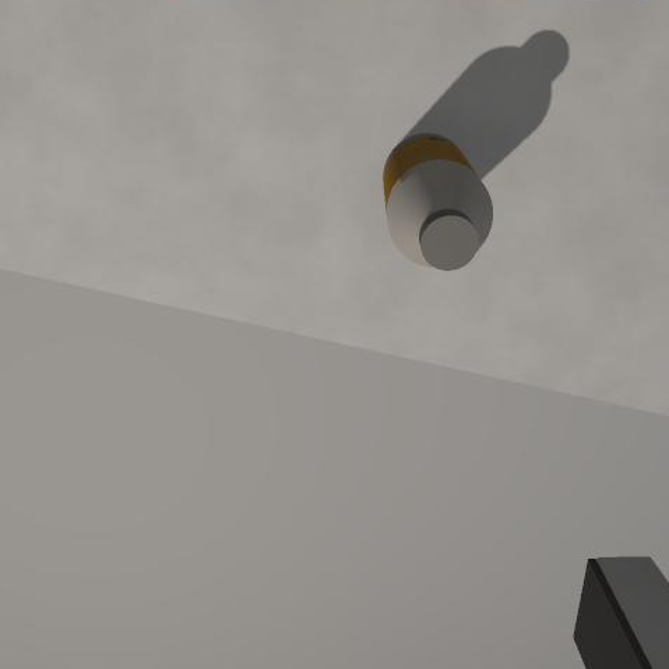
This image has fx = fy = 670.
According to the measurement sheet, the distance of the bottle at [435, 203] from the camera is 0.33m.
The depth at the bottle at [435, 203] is 0.33m.
